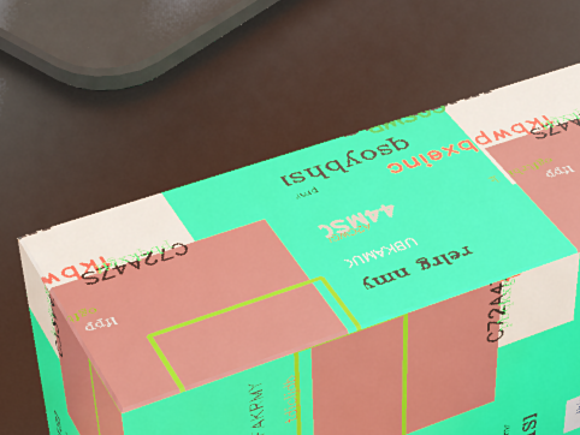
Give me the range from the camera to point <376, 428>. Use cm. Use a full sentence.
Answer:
Point <376, 428> is at a depth of 49.2 centimetres.
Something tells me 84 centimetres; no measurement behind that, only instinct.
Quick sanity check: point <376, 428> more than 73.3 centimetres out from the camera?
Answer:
No
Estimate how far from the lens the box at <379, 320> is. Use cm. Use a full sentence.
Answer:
The z-distance from the camera to the box at <379, 320> is 46.9 centimetres.
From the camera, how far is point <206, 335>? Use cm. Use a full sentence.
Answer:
Point <206, 335> sits 46.6 centimetres from the camera.
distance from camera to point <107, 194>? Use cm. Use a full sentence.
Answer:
The camera is separated from point <107, 194> by 63.2 centimetres.
